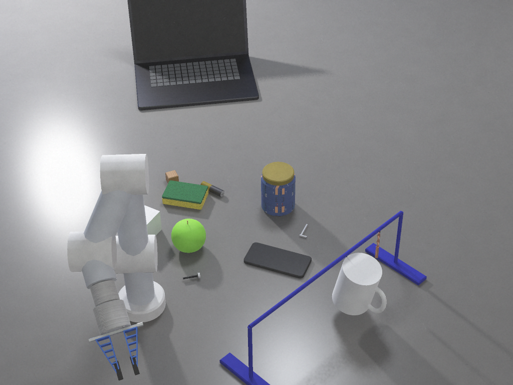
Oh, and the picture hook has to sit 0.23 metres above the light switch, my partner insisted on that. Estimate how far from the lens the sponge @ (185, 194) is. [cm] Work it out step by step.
Physical span ~ 10.9 cm
Endpoints: (164, 191), (206, 198)
Apparent span = sqrt((206 - 164)**2 + (198 - 191)**2) = 43 px
Focal length ~ 950 px
Depth = focal length * physical span / apparent span = 950 * 10.9 / 43 = 240.8 cm
